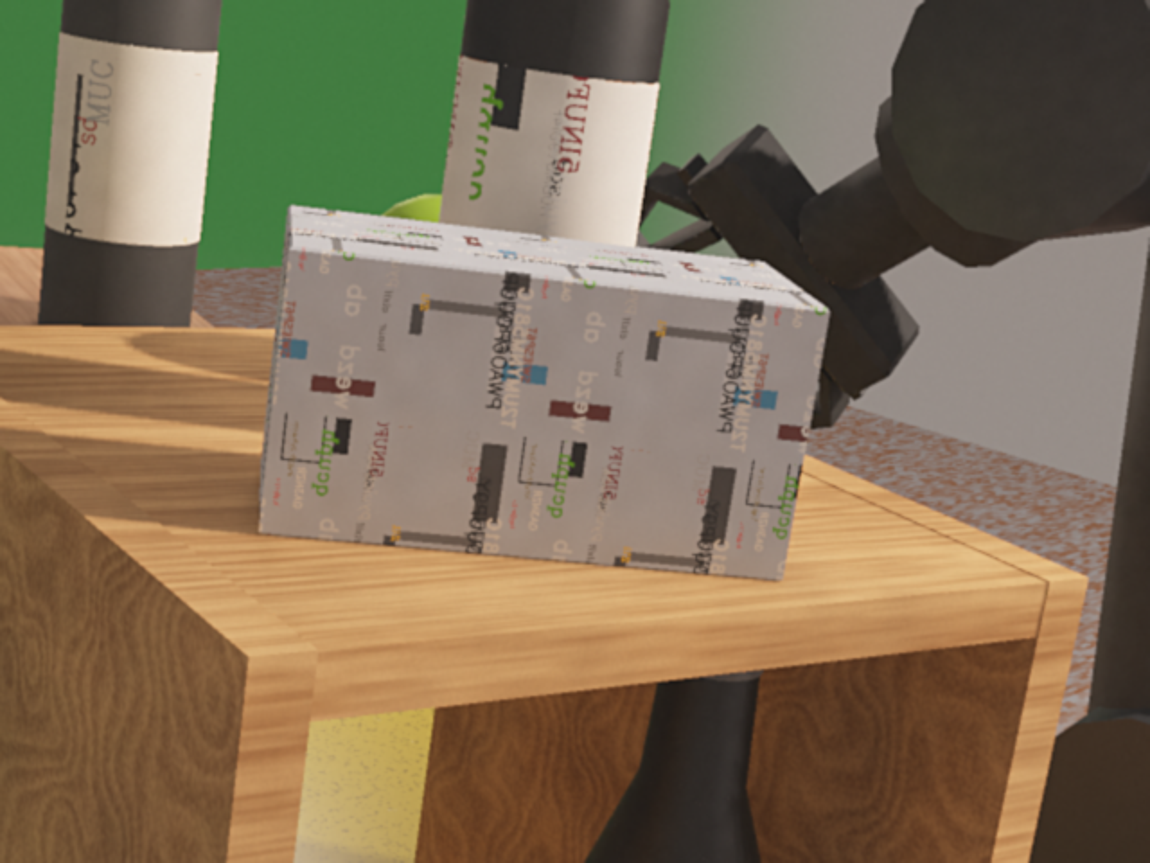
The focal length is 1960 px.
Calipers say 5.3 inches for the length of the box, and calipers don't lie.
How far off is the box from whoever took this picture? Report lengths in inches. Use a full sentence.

In camera coordinates, the box has a depth of 19 inches.

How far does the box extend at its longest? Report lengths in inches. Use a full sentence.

The true length of the box, not its pixel size, is 5.3 inches.

